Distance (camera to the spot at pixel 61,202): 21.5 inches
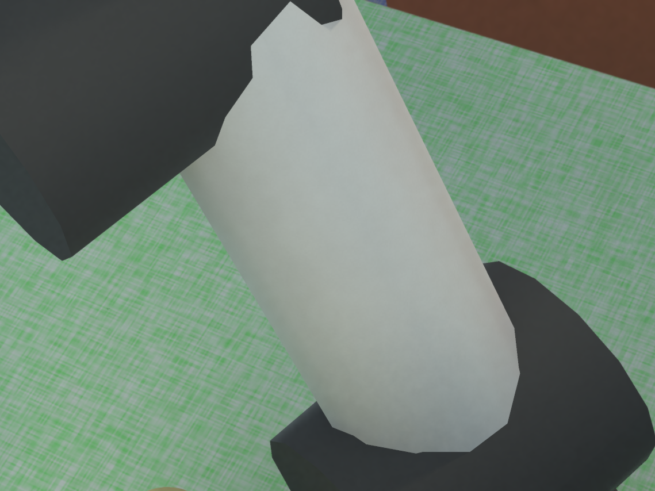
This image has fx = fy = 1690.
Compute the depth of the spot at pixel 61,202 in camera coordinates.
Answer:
21.5 inches
